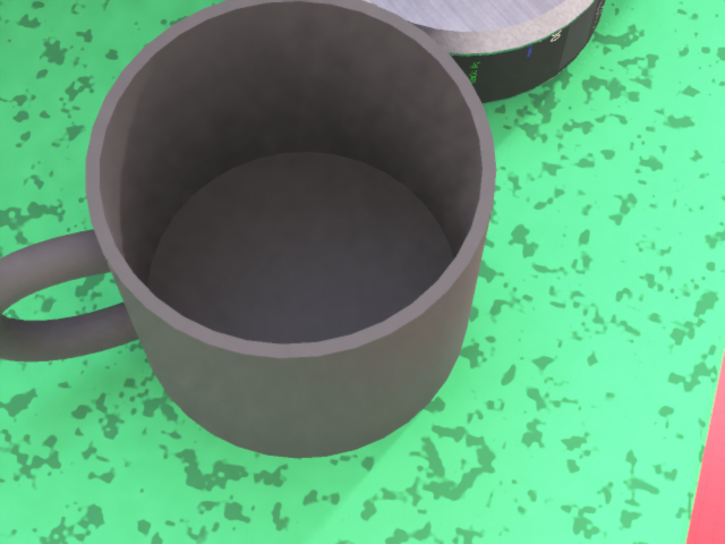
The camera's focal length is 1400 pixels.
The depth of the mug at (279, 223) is 372mm.
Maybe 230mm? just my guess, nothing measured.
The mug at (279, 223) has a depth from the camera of 372mm.
